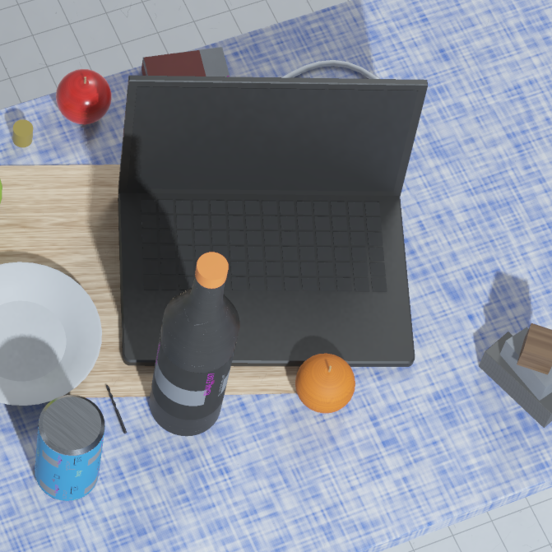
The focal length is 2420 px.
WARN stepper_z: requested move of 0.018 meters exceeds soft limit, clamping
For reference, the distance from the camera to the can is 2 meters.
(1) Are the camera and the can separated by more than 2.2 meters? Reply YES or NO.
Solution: NO.
